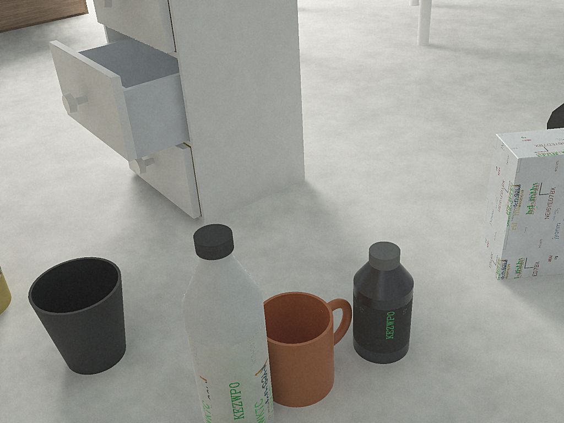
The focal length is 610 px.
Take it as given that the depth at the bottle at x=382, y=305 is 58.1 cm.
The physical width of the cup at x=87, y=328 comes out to 8 cm.
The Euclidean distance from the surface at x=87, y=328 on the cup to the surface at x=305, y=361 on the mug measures 21.6 cm.
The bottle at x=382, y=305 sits 58.1 cm from the camera.
